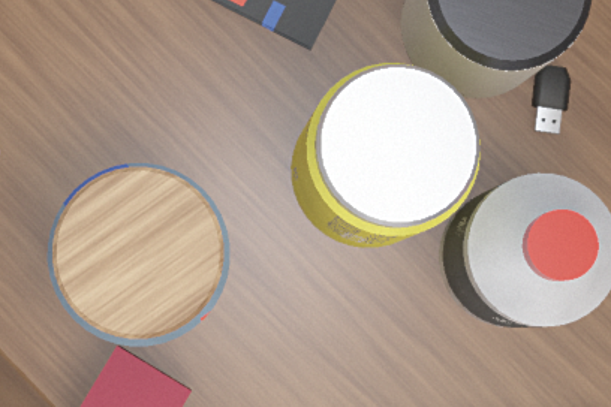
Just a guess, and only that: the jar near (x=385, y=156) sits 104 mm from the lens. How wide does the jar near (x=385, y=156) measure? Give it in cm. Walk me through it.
Distance ≈ 83.4 cm
Opposite edges: (351, 74), (415, 234)
Size in pixels = sqrt((415 - 351)^2 + (234 - 74)^2) = 172 px
Focal length ≈ 1960 px
Physical size = distance * size in pixels / focal length = 83.4 * 172 / 1960 = 7.3 cm
